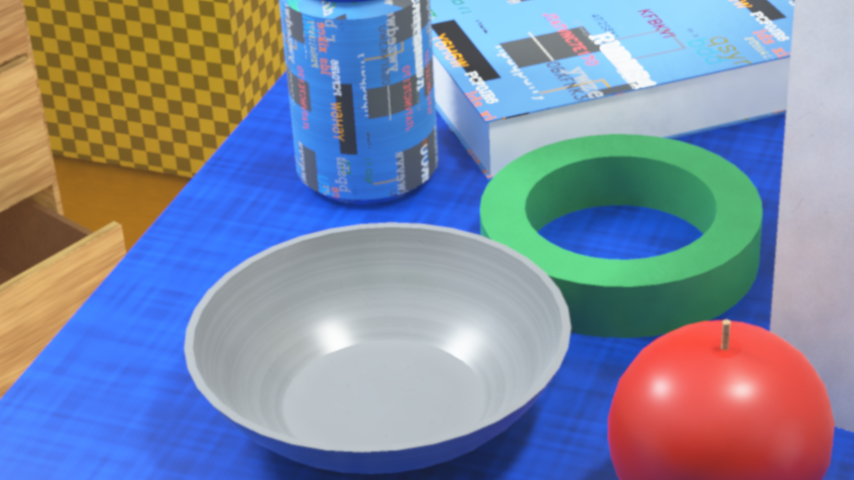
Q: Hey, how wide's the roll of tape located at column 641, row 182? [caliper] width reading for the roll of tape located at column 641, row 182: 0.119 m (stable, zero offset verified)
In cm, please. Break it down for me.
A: Actual span = 11.9 cm (as stated)
There's nothing to calculate: the width is 11.9 cm.
